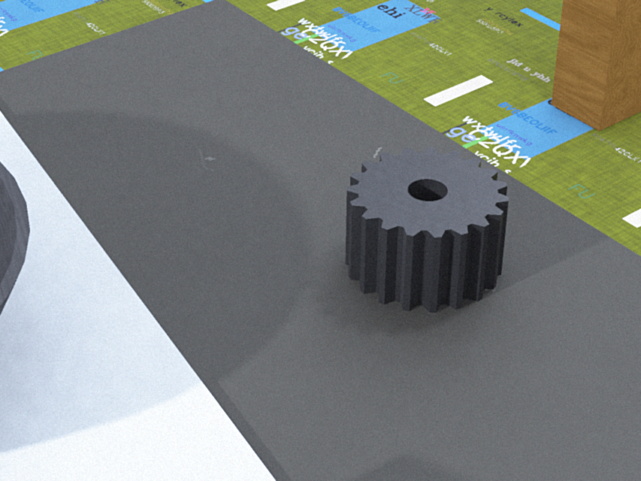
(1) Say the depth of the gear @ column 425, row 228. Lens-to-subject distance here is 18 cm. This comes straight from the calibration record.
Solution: 18 cm
